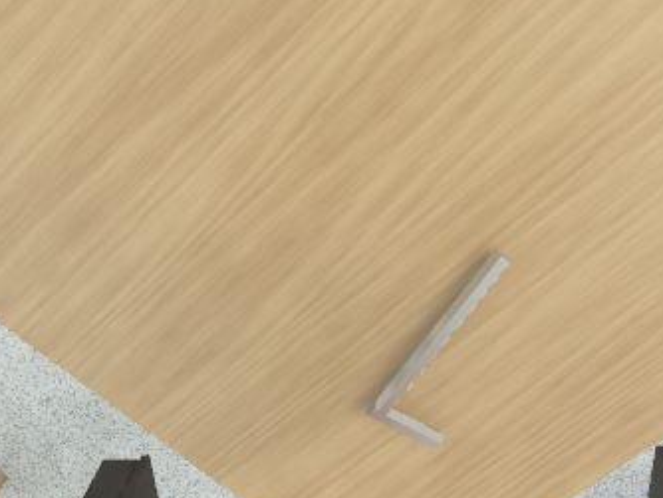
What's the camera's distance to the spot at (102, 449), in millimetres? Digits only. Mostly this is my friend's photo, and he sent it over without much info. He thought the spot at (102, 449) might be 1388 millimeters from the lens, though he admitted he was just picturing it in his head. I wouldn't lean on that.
1377
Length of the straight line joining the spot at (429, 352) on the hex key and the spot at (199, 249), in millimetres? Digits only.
62
